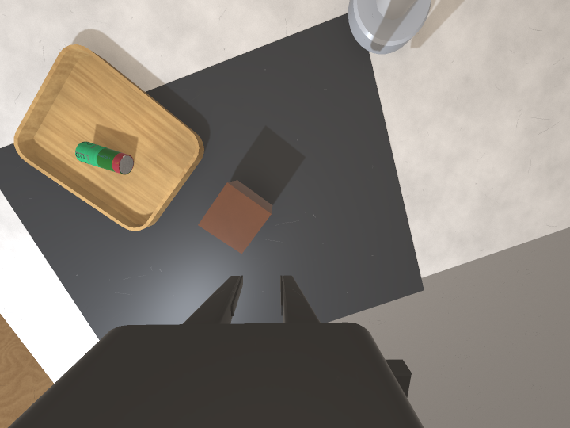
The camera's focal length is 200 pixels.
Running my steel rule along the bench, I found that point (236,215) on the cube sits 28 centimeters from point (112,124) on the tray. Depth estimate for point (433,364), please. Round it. About 156 centimeters
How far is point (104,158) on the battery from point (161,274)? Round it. About 24 centimeters
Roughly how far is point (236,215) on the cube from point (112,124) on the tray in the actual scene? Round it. 28 centimeters
